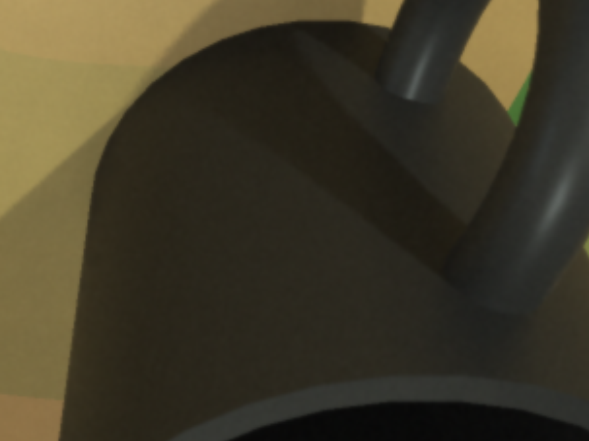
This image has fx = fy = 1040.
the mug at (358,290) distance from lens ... 10.4 cm
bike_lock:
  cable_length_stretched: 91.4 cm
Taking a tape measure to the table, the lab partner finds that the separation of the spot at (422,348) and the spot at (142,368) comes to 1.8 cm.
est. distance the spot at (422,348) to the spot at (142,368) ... 1.8 cm
